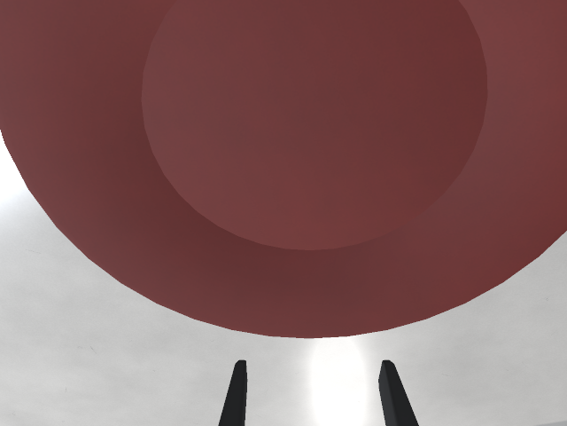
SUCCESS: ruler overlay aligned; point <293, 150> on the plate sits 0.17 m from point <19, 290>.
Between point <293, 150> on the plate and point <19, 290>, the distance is 0.17 m.
